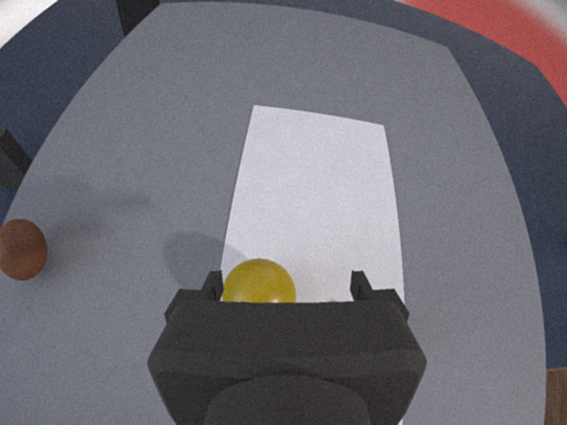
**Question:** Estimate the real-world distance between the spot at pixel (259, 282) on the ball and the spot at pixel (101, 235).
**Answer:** 212 millimetres

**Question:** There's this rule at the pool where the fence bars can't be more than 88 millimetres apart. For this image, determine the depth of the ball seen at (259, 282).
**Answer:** 221 millimetres

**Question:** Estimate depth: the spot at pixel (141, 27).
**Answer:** 529 millimetres

